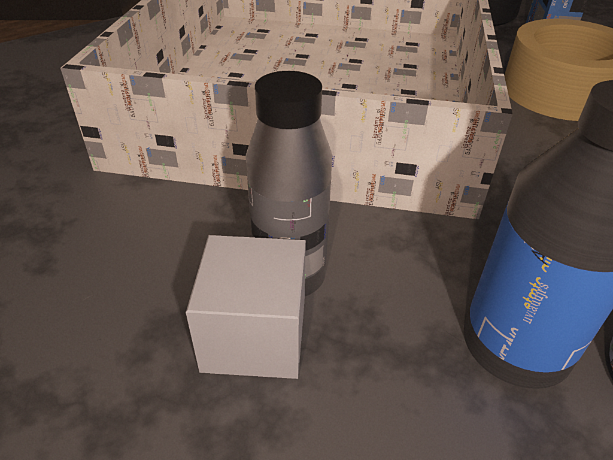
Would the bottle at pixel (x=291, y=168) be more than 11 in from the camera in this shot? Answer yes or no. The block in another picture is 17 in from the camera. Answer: no
